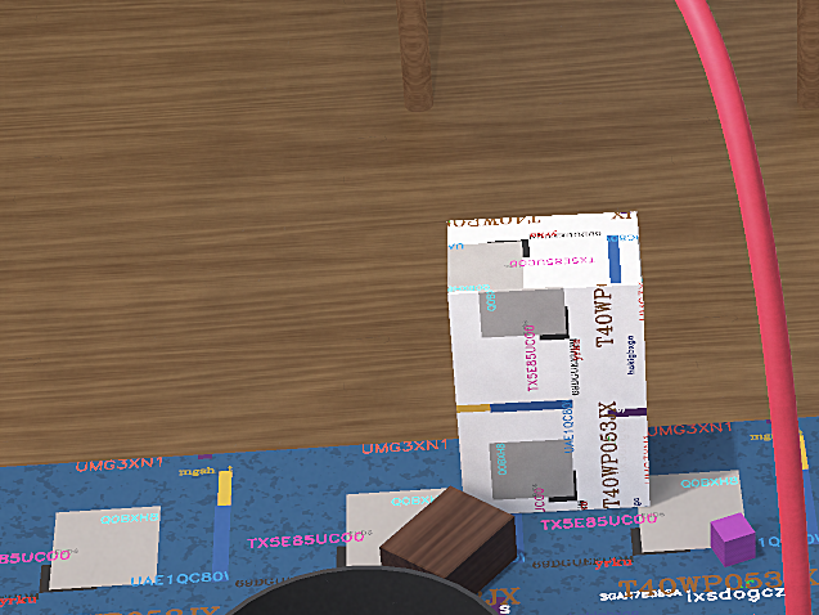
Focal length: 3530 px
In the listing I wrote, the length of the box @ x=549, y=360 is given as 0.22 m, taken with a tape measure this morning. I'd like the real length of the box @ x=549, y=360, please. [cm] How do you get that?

Real size = 22.0 cm (as stated)
So the length is 22.0 cm.
